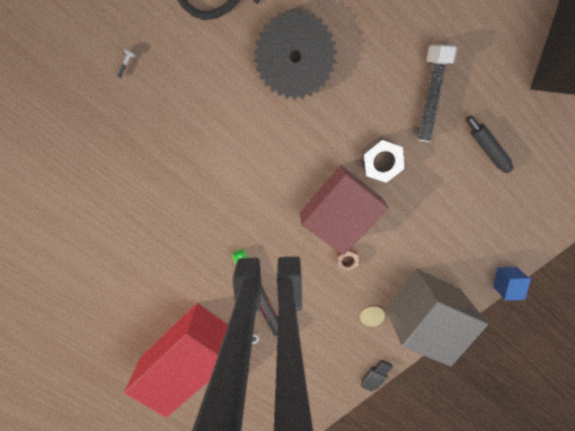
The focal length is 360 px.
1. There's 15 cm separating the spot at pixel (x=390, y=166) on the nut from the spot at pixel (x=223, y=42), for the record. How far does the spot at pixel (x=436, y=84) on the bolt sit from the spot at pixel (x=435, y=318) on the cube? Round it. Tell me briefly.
I get 17 cm.
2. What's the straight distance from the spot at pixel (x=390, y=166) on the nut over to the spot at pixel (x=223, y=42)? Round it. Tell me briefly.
Based on your figure, 15 cm.
